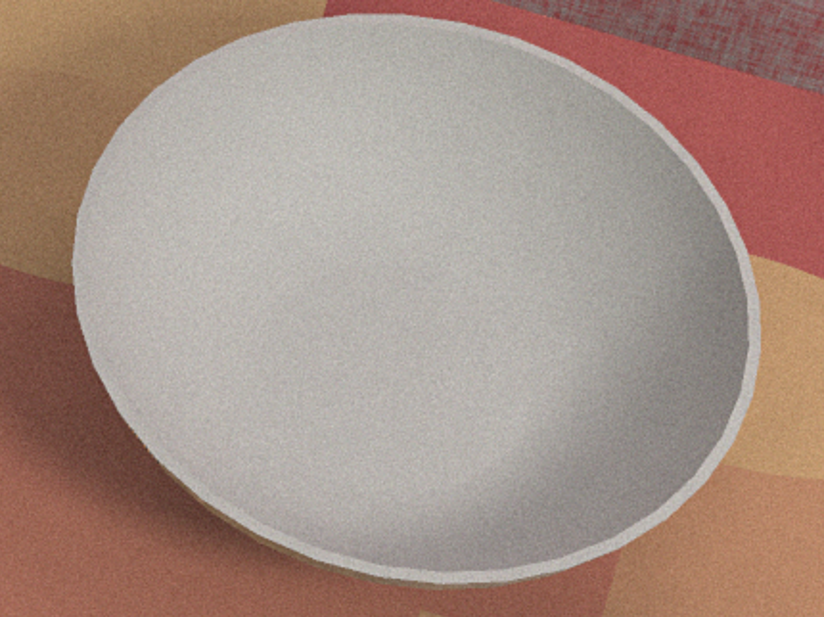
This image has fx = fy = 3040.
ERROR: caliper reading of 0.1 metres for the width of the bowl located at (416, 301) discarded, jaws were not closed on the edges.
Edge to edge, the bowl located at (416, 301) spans 0.16 metres.
